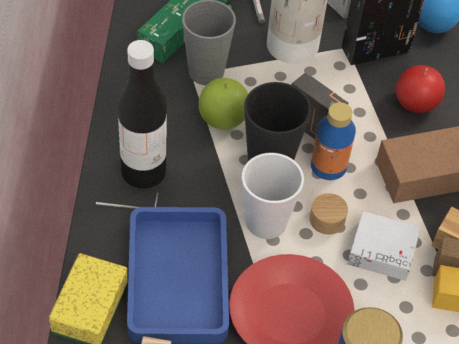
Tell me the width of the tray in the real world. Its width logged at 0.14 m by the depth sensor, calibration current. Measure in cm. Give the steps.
Physical span = 14.0 cm (as stated)
There's nothing to calculate: the width is 14.0 cm.
